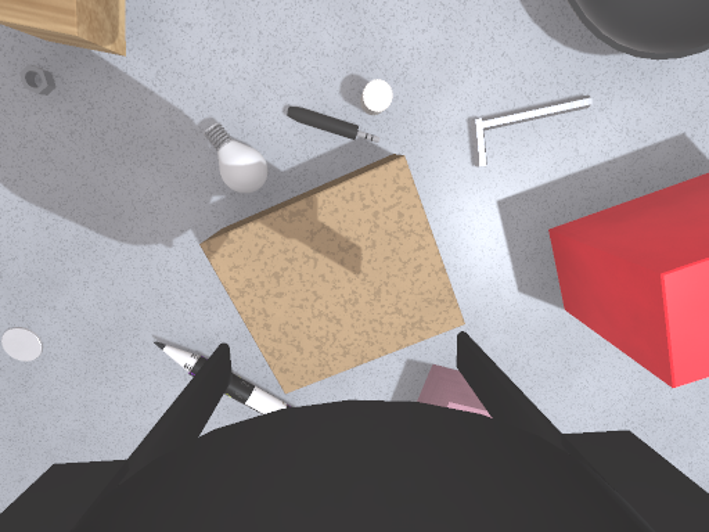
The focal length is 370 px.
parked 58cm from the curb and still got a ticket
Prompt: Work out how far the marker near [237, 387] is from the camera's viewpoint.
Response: 26.1cm

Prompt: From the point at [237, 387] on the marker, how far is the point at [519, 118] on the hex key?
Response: 25.3cm

